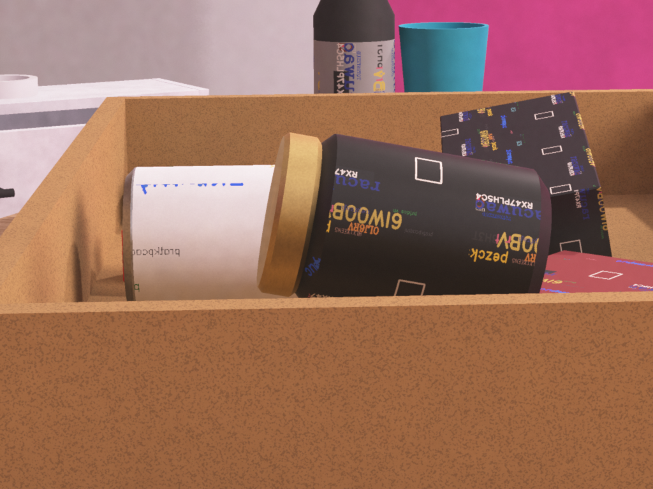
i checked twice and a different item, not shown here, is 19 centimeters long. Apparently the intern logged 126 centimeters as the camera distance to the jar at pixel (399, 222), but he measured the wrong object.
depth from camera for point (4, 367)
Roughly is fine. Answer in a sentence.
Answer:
The depth is 53 centimeters.
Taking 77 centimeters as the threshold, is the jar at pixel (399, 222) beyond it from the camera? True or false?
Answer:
false
